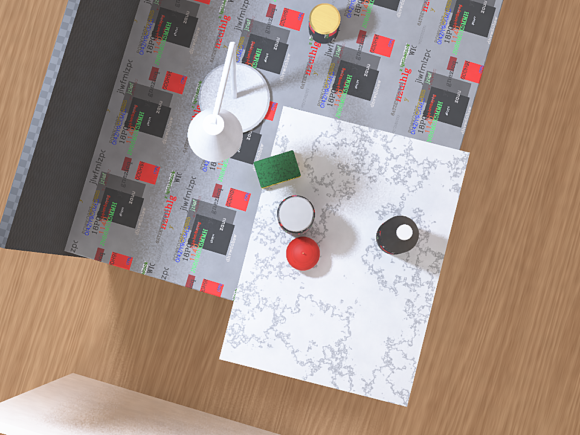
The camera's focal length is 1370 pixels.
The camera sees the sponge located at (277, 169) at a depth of 9.6 feet.
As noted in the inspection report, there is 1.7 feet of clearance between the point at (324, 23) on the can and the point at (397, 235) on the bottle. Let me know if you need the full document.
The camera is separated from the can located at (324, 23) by 9.6 feet.
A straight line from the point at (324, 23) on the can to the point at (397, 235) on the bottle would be 1.7 feet long.
